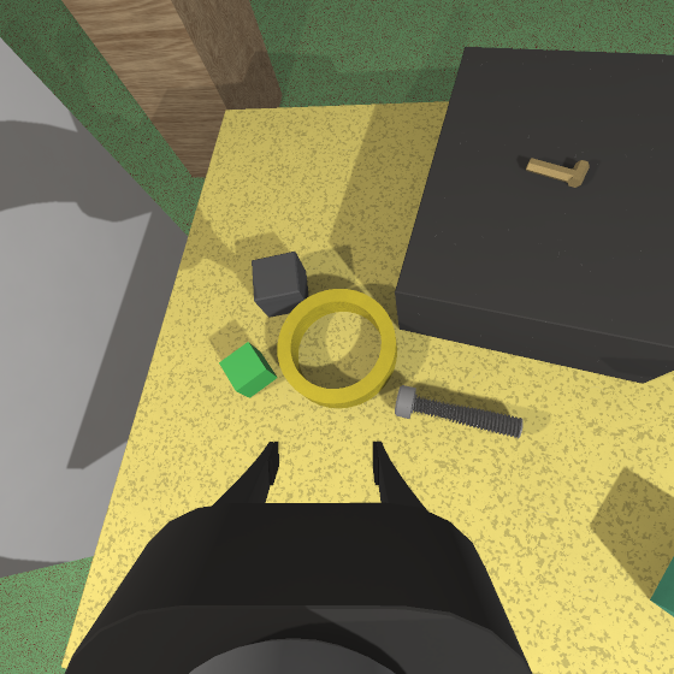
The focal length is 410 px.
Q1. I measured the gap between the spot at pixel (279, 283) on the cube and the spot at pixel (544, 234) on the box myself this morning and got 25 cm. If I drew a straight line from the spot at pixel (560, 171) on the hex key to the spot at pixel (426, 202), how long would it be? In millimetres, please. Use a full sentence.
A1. Between the spot at pixel (560, 171) on the hex key and the spot at pixel (426, 202), the distance is 112 millimetres.

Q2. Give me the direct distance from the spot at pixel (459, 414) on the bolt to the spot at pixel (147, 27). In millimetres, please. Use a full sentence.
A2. As the crow flies, the spot at pixel (459, 414) on the bolt to the spot at pixel (147, 27) is 1661 millimetres.

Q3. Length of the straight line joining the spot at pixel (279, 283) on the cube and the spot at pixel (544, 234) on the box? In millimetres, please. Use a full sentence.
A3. The vector from the spot at pixel (279, 283) on the cube to the spot at pixel (544, 234) on the box has a length of 250 millimetres.

